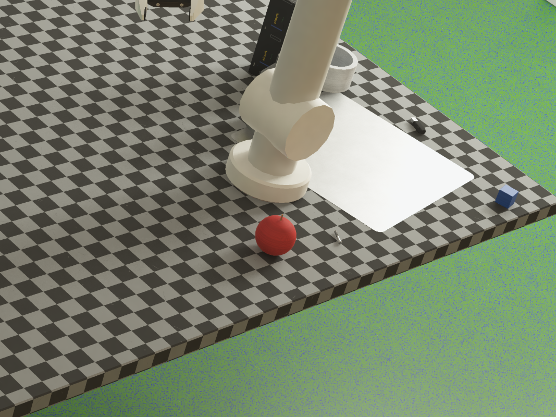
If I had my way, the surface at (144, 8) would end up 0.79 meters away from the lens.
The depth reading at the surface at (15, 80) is 3.07 meters.
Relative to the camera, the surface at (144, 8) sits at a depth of 2.65 meters.
